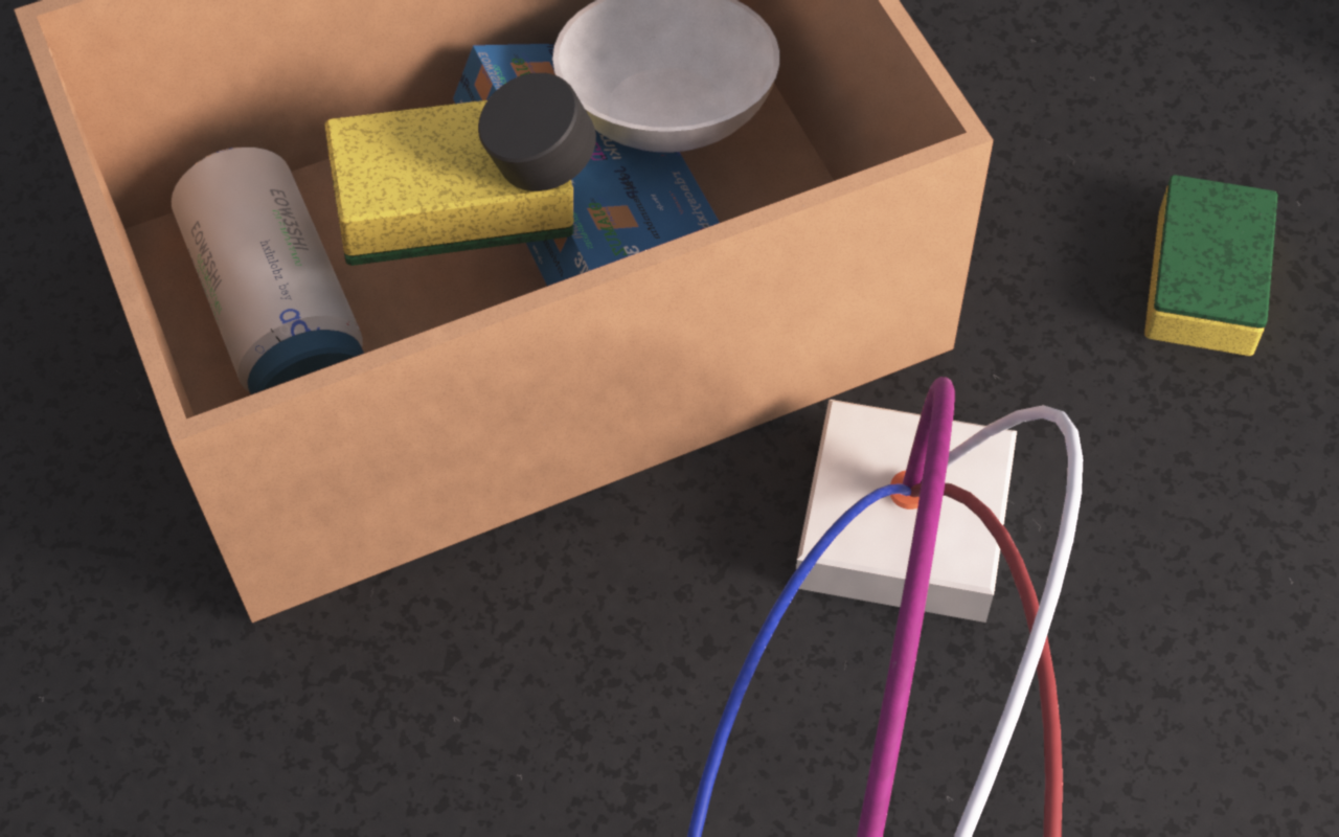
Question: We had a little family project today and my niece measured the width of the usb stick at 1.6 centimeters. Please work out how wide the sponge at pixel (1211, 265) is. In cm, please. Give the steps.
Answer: Distance from the camera ~ 103.0 cm
Edge pixels: (1154, 258), (1270, 272)
Apparent span = sqrt((1270 - 1154)**2 + (272 - 258)**2) = 117 px
Focal length ~ 2020 px
Actual span = distance from the camera * apparent span / focal length = 103.0 * 117 / 2020 = 6.0 cm
